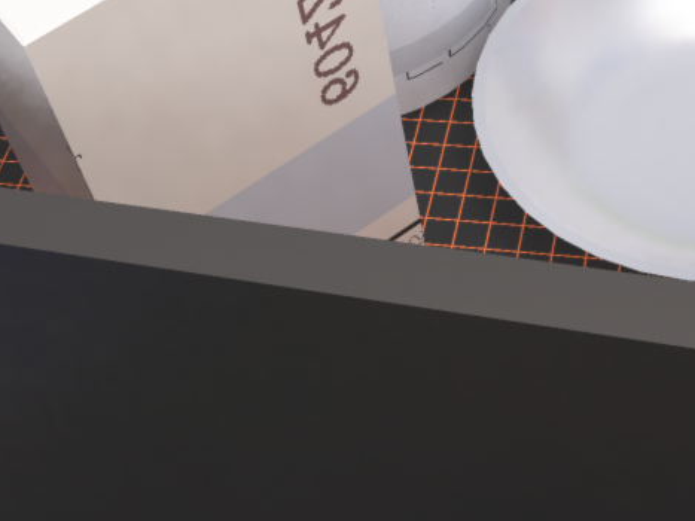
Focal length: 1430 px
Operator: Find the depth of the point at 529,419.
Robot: Maybe 149 millimetres.
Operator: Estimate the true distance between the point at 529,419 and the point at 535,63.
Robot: approx 233 millimetres
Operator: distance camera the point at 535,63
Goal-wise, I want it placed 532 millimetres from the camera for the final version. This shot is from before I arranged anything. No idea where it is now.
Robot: 370 millimetres from the camera.
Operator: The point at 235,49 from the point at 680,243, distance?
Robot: Looks like 133 millimetres.
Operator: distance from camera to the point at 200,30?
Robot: Looks like 251 millimetres.
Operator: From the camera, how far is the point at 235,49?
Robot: About 259 millimetres from the camera.
